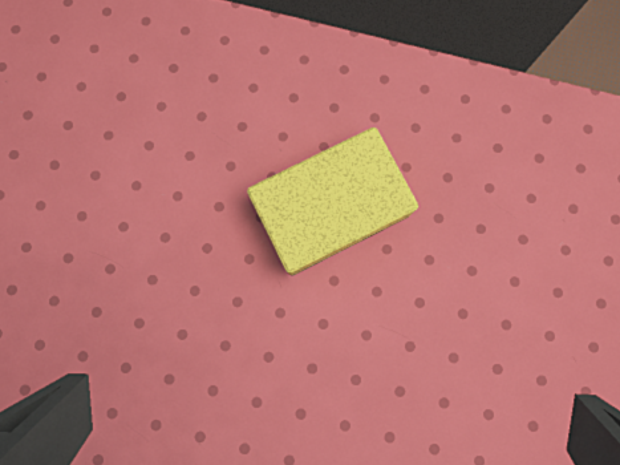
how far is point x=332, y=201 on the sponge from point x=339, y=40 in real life 6 inches.
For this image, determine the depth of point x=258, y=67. 18.2 inches.
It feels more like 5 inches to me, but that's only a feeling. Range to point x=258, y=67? 18.2 inches.
